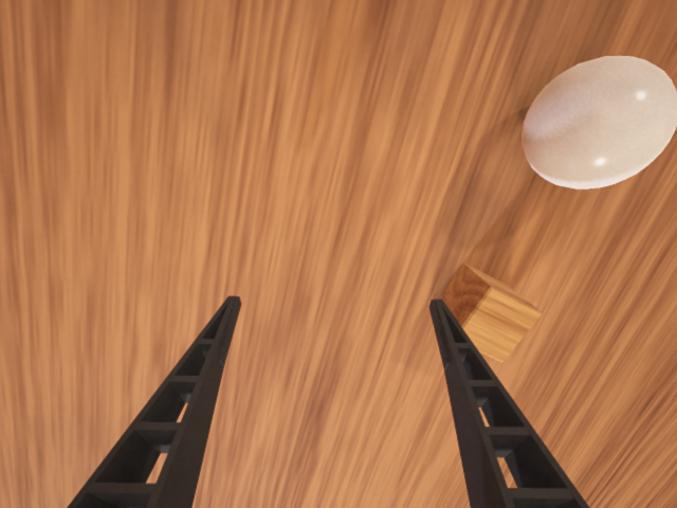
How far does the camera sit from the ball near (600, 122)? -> It's about 9.1 centimetres away.
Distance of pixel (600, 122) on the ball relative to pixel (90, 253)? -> Just about 18.1 centimetres.
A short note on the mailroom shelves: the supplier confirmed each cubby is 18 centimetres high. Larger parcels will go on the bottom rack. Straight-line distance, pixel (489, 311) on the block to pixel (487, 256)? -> Close to 3 centimetres.
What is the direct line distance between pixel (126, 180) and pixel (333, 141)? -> The distance is about 7.9 centimetres.
